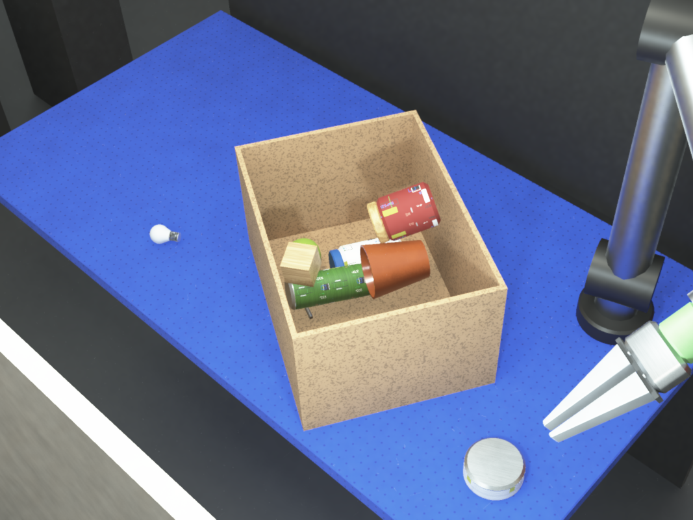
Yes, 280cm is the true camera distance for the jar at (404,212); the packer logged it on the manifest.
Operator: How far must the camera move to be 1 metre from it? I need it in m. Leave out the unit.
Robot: 1.8
